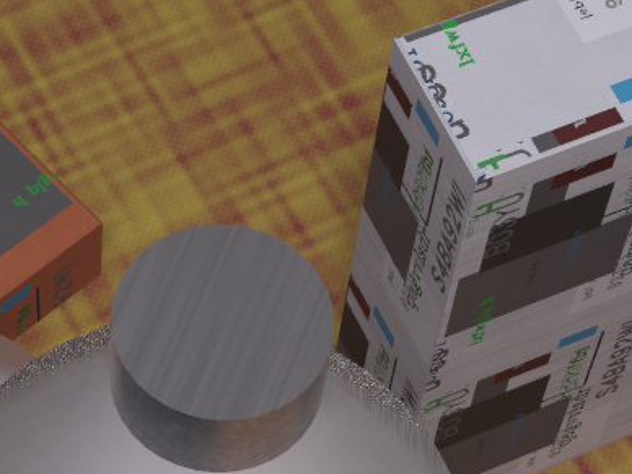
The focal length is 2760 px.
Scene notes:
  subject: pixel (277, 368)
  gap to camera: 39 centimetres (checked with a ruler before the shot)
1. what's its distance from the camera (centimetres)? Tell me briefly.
It's 39 centimetres away.
